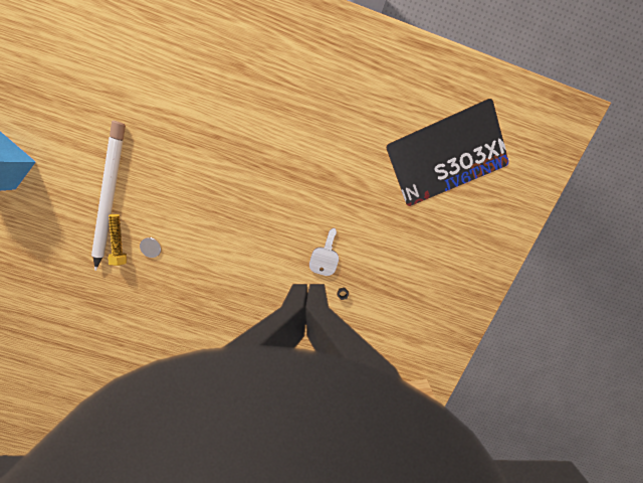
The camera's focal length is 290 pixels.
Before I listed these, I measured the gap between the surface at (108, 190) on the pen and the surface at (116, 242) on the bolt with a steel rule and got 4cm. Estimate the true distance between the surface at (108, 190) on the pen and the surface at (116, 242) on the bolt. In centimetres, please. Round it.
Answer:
4cm
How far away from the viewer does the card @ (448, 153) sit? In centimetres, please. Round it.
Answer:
Approx. 21cm
